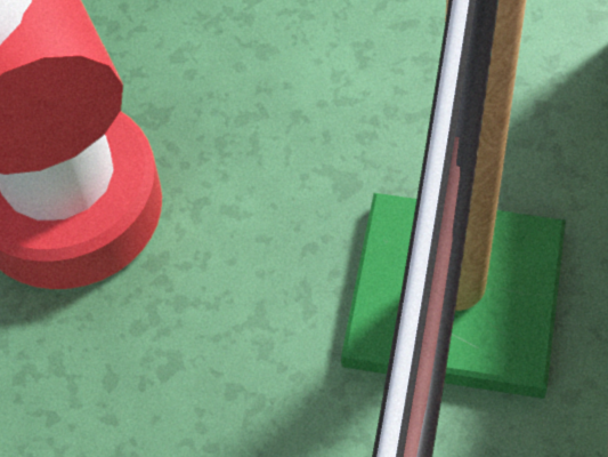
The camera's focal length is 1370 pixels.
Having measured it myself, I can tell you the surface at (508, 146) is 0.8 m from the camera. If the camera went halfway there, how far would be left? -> 0.4 m
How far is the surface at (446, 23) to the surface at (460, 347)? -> 0.403 m
